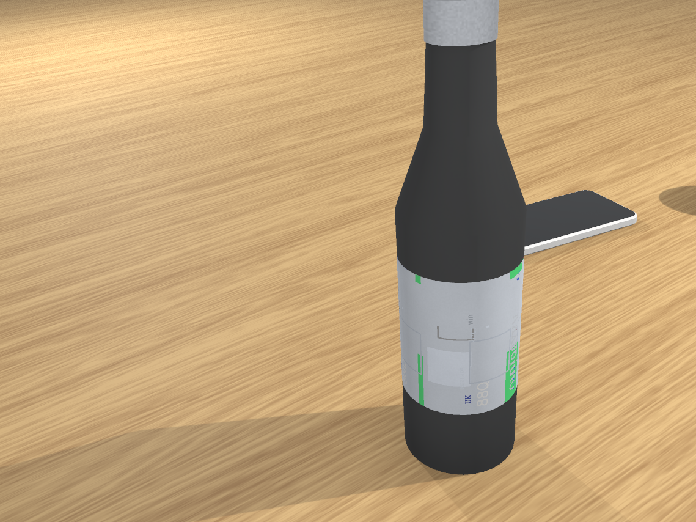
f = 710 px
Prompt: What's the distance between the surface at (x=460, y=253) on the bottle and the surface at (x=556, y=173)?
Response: Around 17.6 inches.

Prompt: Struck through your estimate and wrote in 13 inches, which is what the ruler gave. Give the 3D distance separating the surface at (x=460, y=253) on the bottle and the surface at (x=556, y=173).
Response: 13 inches.

